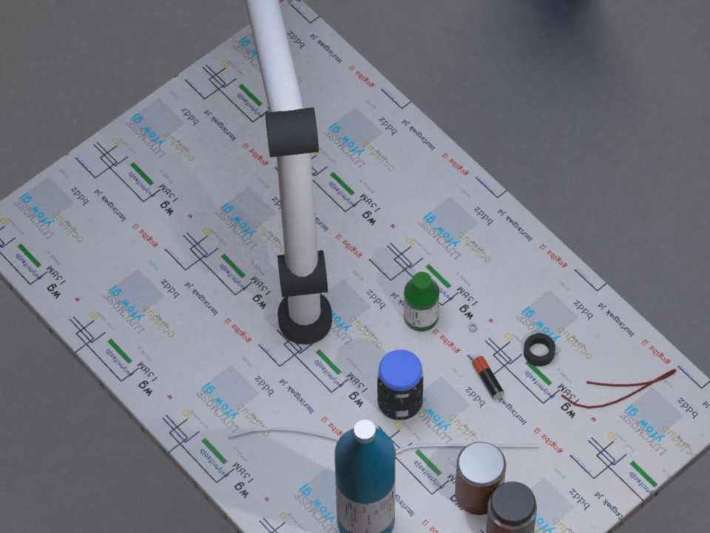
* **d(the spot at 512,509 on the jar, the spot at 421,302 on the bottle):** 0.38 m
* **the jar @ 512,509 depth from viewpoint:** 3.7 m
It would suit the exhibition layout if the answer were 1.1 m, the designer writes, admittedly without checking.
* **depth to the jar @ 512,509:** 3.7 m
